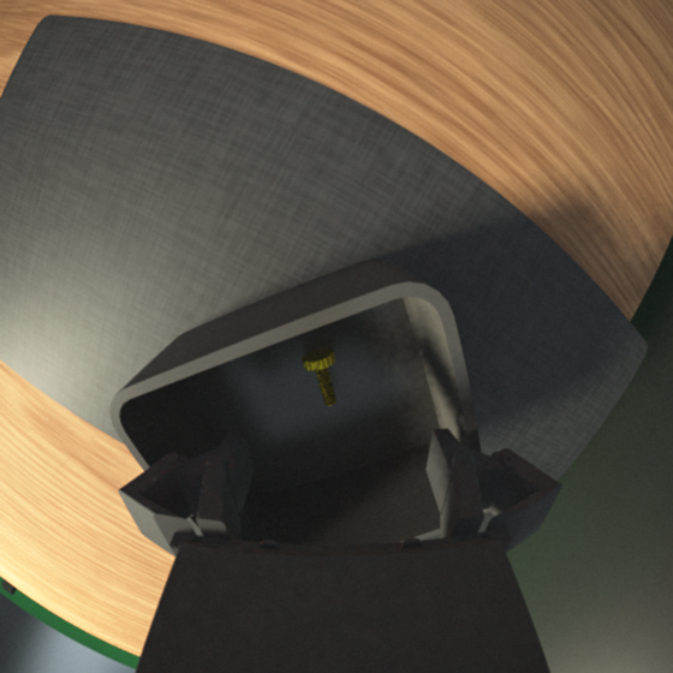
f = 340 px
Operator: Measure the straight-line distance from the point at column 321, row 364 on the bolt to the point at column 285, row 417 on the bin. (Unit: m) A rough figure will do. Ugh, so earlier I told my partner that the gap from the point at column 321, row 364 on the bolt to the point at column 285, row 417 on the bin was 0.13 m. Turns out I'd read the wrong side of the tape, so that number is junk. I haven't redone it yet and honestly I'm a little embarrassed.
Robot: 0.04 m
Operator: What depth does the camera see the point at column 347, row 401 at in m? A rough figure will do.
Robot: 0.17 m
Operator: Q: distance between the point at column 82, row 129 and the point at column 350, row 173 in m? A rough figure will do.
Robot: 0.14 m
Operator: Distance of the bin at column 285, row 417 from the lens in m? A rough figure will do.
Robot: 0.17 m
